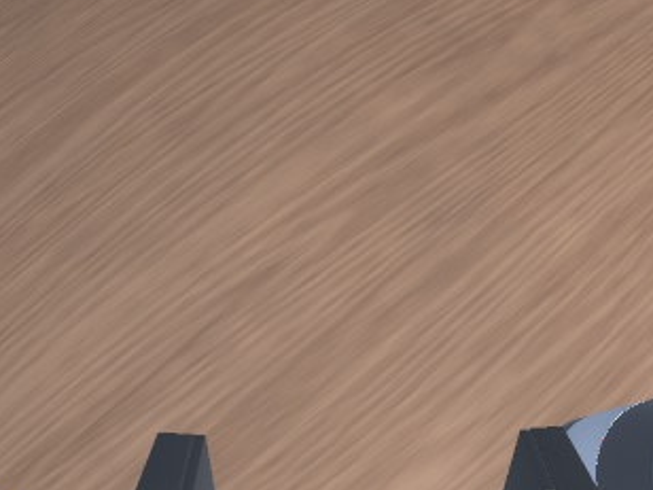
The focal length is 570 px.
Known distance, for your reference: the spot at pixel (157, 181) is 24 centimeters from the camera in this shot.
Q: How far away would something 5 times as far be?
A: It works out to 120 centimeters.
